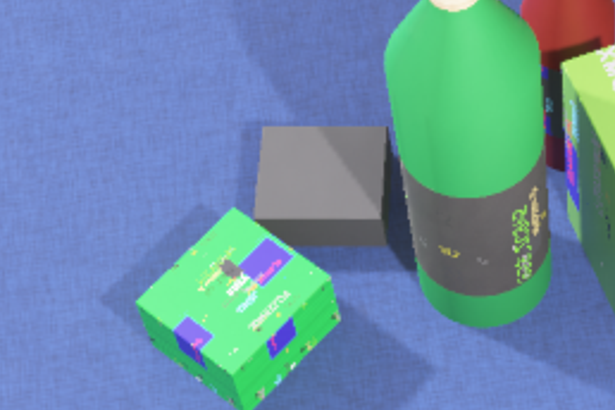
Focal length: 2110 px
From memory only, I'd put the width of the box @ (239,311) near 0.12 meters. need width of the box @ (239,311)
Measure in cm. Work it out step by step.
Distance ≈ 133.3 cm
Opposite edges: (183, 367), (295, 252)
Span in pixels = √((295 − 183)² + (367 − 252)²) = 161 px
Physical span = distance × span in pixels ÷ focal length = 133.3 × 161 ÷ 2110 = 10.2 cm
